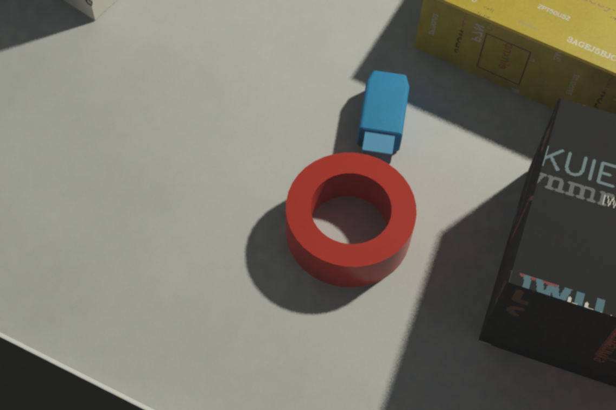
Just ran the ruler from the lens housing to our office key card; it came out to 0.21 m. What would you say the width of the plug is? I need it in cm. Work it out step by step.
Depth ≈ 42.5 cm
Edges: (360, 113), (404, 120)
Size in pixels = √((404 − 360)² + (120 − 113)²) = 45 px
Focal length ≈ 1010 px
Actual size = depth × size in pixels / focal length = 42.5 × 45 / 1010 = 1.9 cm
